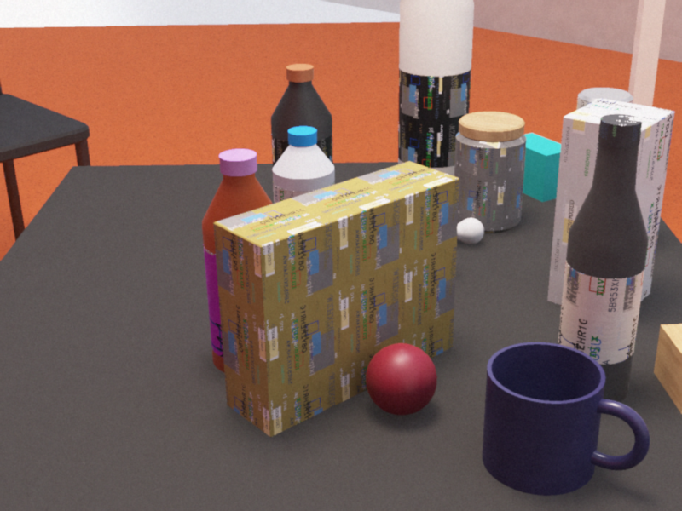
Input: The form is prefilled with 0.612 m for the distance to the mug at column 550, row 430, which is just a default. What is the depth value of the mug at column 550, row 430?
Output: Around 0.649 m
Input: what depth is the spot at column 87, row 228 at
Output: Around 1.121 m
